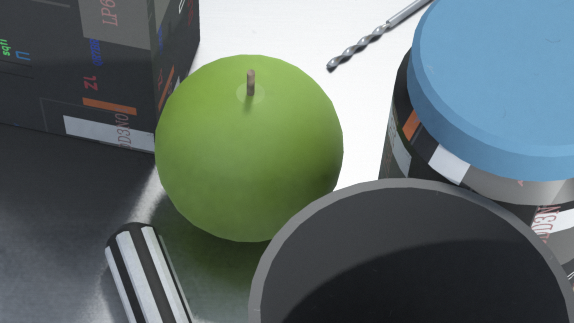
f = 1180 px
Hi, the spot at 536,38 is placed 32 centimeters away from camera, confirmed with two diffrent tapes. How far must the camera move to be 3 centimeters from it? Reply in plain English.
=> That would be 29 centimeters.
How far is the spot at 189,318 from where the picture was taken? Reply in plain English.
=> 37 centimeters.
